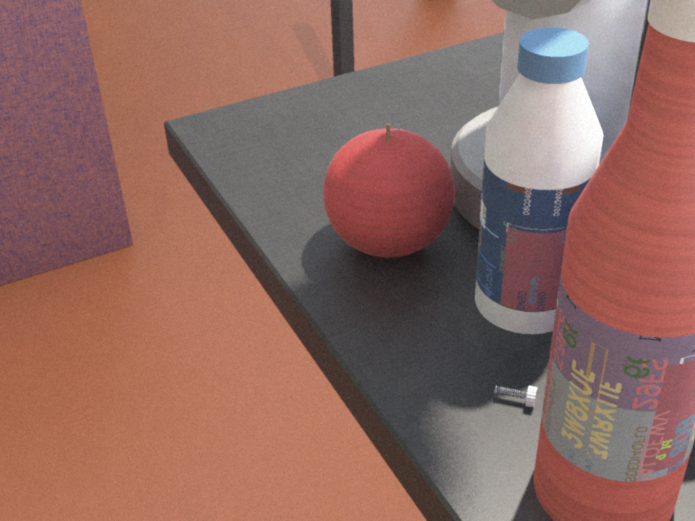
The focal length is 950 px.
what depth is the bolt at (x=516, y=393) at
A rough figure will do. That's 45 centimeters.
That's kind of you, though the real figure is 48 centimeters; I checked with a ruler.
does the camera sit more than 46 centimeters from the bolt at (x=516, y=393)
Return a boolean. True
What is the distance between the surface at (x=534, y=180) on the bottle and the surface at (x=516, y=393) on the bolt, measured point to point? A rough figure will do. 11 centimeters
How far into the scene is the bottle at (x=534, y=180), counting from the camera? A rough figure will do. The depth is 46 centimeters.
